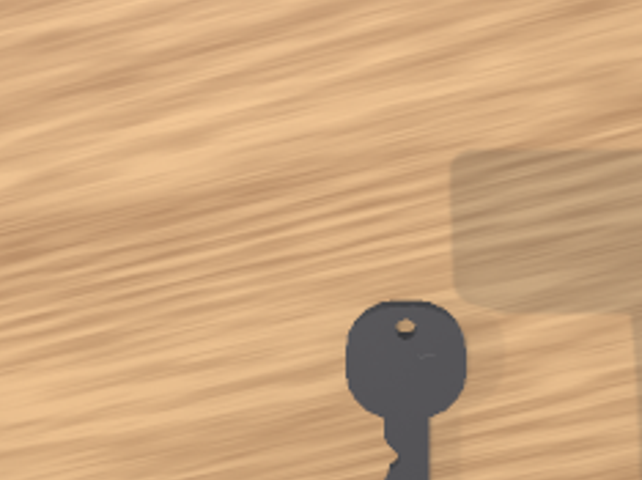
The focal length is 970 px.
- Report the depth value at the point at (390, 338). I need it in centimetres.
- about 18.6 centimeters
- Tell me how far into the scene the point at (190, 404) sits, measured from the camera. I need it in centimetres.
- about 19.6 centimeters
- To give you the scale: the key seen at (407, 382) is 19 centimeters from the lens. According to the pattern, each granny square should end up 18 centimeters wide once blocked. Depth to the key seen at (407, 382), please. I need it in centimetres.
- 19 centimeters
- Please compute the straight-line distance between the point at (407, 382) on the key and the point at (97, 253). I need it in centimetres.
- about 6.5 centimeters
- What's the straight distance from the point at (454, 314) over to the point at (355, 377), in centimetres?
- about 2.3 centimeters
